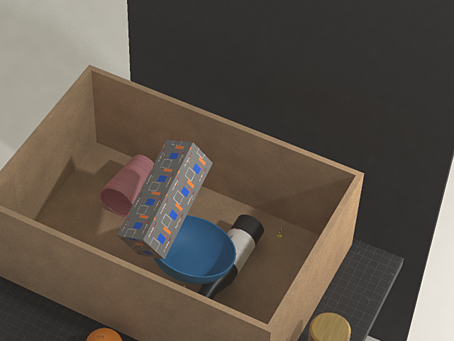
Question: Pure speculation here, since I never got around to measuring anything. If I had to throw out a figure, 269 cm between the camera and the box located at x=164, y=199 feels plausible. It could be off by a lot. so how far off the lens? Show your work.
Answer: True span ≈ 22.7 cm
Edge pixels: (137, 253), (192, 142)
Span in the image = √((192 - 137)² + (253 - 142)²) = 124 px
Focal length ≈ 1250 px
Depth = focal length · true span / span in the image = 1250 · 22.7 / 124 = 228.8 cm
